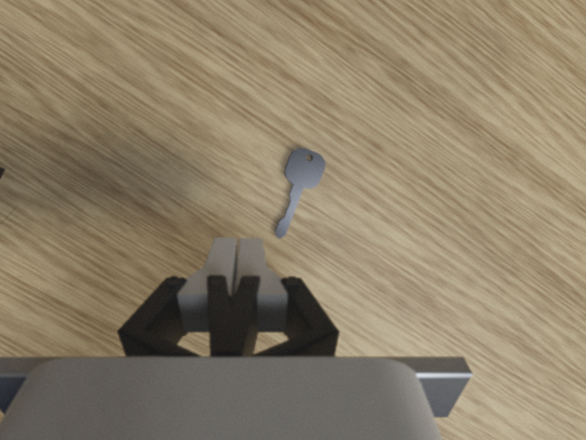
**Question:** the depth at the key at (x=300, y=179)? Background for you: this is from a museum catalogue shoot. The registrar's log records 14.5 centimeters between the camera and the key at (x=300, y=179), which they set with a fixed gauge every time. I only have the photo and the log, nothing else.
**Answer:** 14.5 centimeters

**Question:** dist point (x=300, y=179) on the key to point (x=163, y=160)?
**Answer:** 5.8 centimeters

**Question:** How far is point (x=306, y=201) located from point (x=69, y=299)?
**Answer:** 10.9 centimeters

